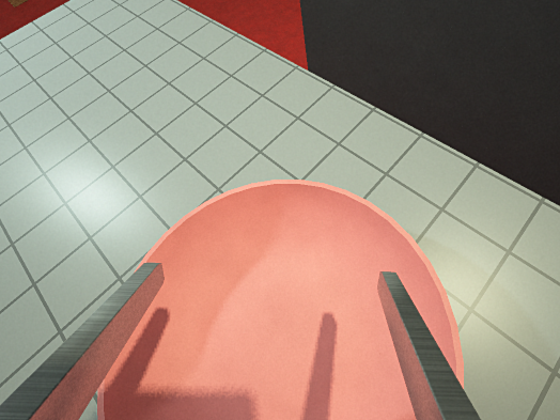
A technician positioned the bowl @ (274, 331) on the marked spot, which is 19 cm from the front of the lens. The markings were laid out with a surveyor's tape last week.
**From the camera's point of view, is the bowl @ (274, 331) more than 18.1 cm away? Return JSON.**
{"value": true}

